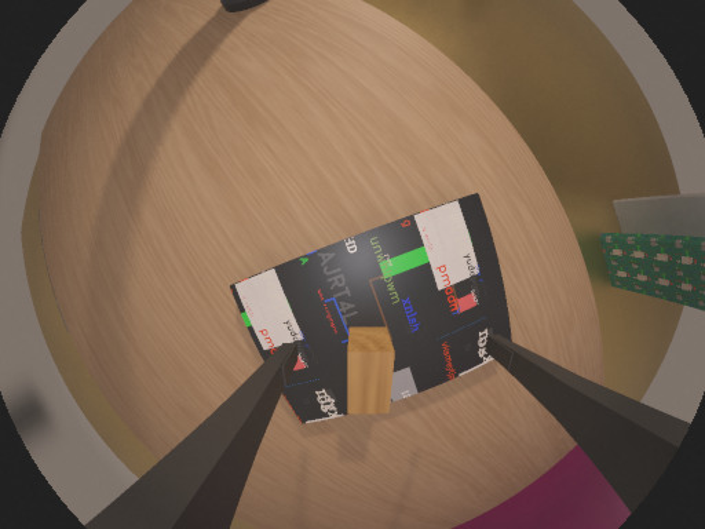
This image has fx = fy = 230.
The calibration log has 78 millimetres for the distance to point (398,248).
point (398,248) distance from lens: 78 millimetres
